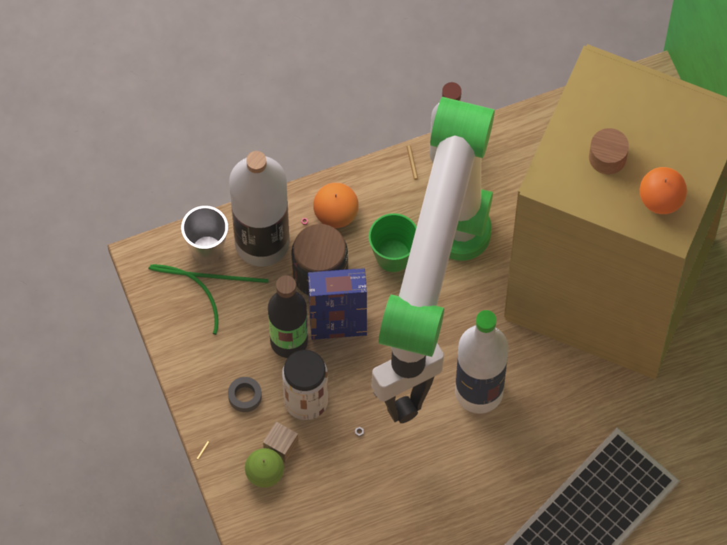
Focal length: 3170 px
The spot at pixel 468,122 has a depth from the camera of 4.55 meters.
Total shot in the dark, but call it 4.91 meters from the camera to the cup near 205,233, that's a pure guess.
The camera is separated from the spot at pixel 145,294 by 5.04 meters.
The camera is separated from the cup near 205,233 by 5.06 meters.
